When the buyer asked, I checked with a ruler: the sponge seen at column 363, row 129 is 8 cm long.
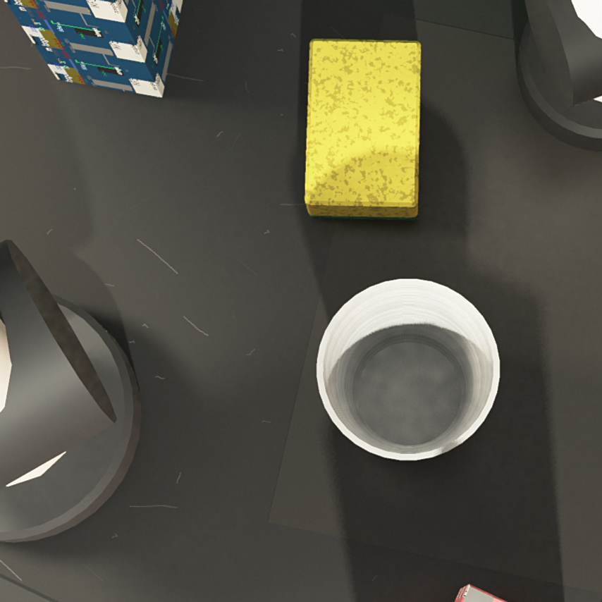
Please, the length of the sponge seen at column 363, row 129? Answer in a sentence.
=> That's given as 8 cm.
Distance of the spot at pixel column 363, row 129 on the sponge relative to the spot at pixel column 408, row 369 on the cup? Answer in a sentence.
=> It comes to 11 cm.
